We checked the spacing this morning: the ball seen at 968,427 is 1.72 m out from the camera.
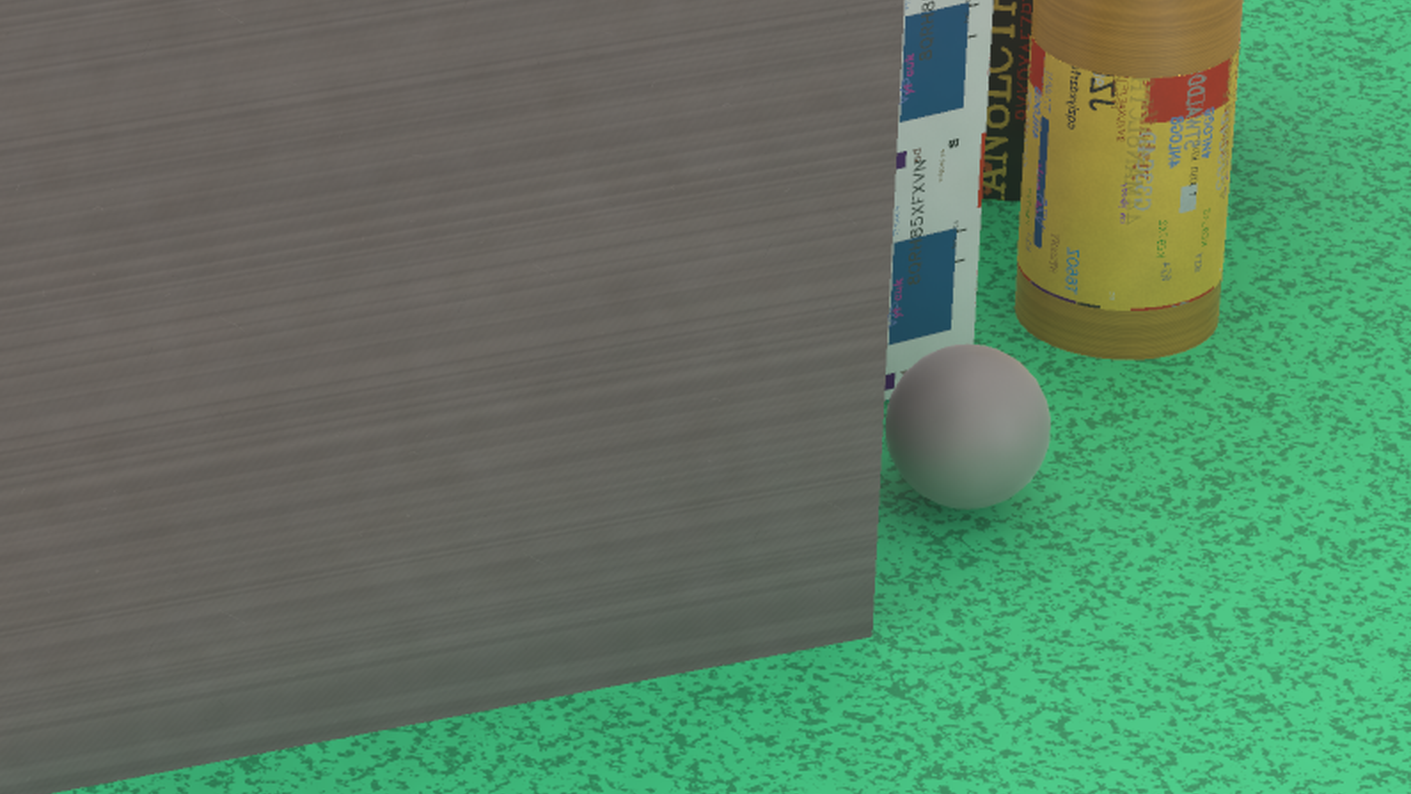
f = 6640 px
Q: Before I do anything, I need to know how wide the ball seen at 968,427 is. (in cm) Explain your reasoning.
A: Depth = 172.0 cm, as given
Opposite edges: (886, 427), (1049, 427)
Span in the image = 1049 - 886 = 163 px
True span = depth * span in the image / focal length = 172.0 * 163 / 6640 = 4.2 cm
